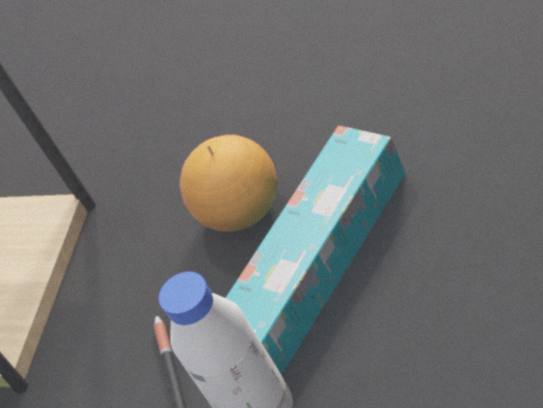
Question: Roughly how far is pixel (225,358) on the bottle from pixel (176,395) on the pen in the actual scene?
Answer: 4 inches.

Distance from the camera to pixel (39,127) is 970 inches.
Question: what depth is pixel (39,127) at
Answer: I think there's been a mix-up: it looks like 40 inches, not 970 inches.

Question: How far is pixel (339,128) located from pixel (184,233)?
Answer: 6 inches.

